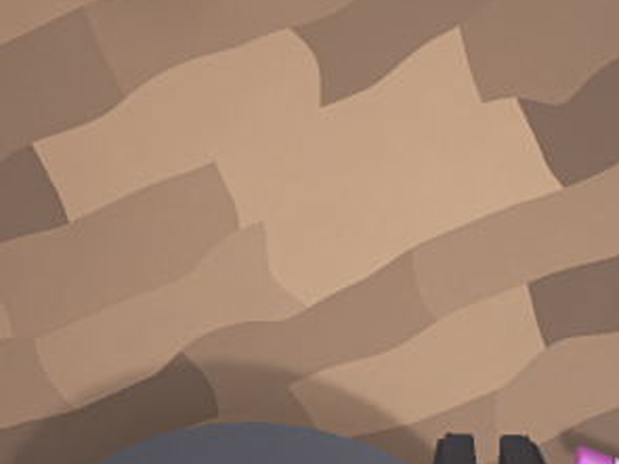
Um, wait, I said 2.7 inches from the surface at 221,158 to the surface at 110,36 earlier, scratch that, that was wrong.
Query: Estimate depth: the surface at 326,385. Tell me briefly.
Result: The surface at 326,385 is at a depth of 8.4 inches.
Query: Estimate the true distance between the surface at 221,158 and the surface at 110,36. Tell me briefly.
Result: A string stretched from the surface at 221,158 to the surface at 110,36 would measure 2.2 inches.
